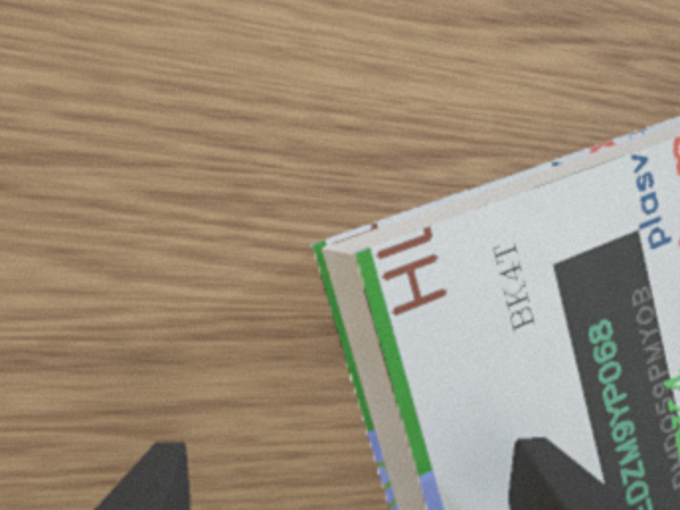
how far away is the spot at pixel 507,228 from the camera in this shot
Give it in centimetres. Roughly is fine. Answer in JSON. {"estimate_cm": 13}
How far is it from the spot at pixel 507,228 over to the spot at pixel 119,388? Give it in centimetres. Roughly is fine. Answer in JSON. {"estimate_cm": 9}
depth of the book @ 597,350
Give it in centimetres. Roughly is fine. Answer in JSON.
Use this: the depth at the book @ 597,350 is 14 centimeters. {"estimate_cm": 14}
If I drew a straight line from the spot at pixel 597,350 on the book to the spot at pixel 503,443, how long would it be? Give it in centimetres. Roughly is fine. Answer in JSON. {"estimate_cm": 3}
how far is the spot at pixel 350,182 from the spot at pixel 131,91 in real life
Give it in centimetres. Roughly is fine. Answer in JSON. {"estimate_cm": 5}
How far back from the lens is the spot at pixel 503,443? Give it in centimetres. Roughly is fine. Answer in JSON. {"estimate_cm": 13}
